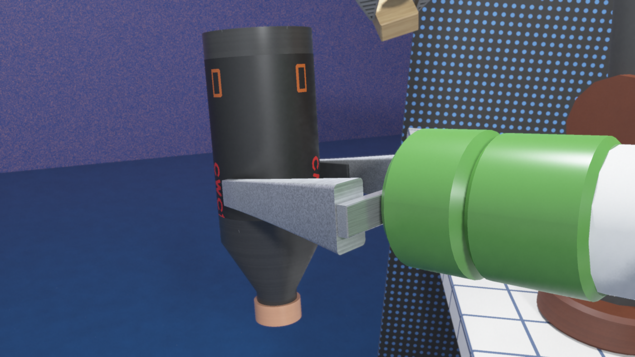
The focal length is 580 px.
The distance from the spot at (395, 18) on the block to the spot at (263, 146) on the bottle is 45 cm.
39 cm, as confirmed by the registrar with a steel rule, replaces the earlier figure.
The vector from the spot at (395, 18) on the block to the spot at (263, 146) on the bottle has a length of 39 cm.
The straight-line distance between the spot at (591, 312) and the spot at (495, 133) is 27 cm.
